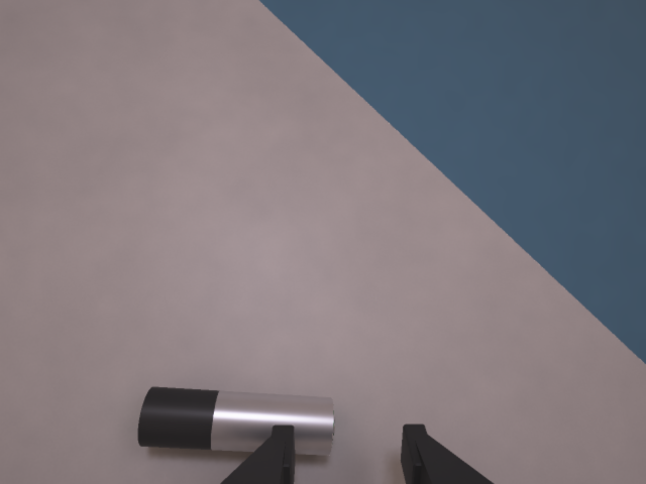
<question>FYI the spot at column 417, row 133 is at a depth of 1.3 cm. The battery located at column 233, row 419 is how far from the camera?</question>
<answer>15.4 cm</answer>
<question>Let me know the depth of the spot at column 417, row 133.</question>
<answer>It looks closer to 128.6 cm, so I'd double-check that 1.3 cm.</answer>
